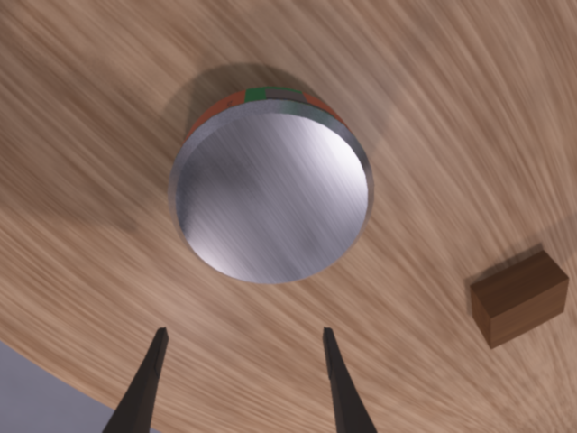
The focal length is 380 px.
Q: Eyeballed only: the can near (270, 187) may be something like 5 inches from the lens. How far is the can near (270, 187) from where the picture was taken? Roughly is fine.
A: approximately 6 inches
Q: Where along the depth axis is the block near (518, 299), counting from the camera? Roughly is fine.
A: approximately 8 inches
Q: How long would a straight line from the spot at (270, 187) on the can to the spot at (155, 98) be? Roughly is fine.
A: approximately 3 inches
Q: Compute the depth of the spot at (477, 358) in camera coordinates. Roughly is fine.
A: approximately 11 inches
